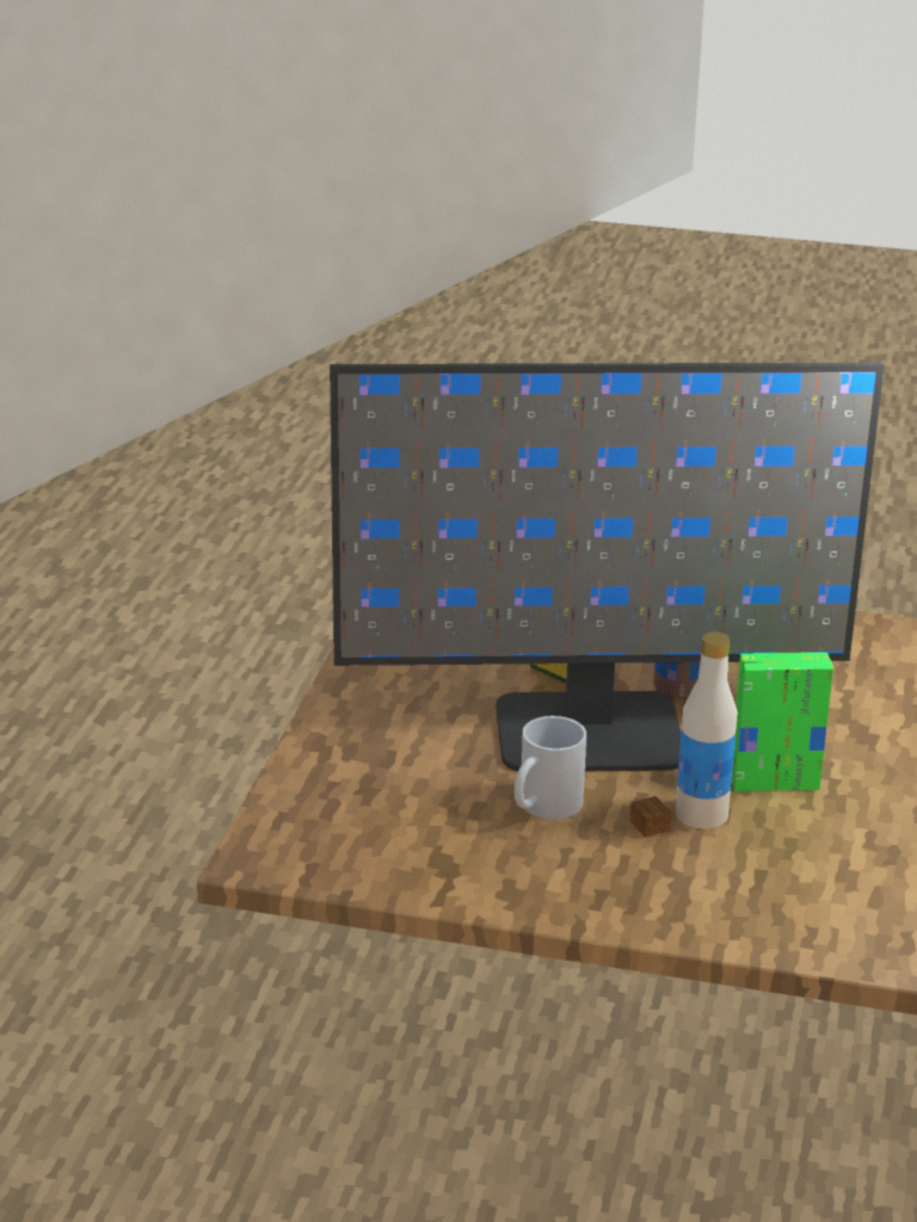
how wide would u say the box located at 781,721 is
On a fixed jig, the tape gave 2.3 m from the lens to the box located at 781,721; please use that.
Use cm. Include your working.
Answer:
Depth ~ 230.0 cm (as stated)
Edges: (737, 719), (826, 724)
Span in pixels = sqrt((826 - 737)**2 + (724 - 719)**2) = 89 px
Focal length ~ 2220 px
Actual span = depth * span in pixels / focal length = 230.0 * 89 / 2220 = 9.2 cm
